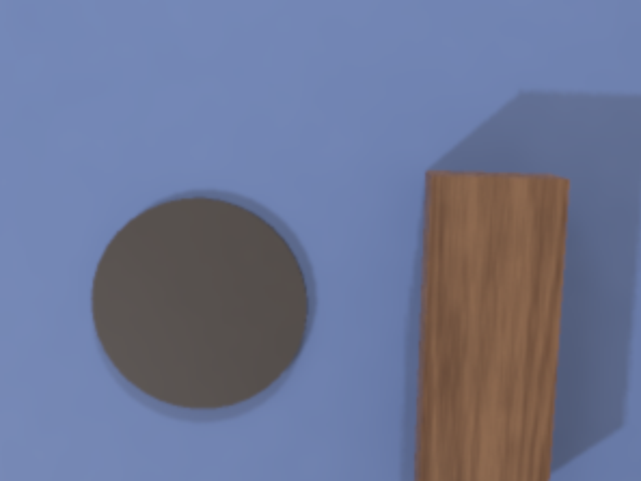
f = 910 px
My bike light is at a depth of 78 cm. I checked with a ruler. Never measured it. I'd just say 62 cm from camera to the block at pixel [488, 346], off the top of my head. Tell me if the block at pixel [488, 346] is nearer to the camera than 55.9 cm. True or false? true
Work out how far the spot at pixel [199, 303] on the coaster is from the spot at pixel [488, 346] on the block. 11.7 cm
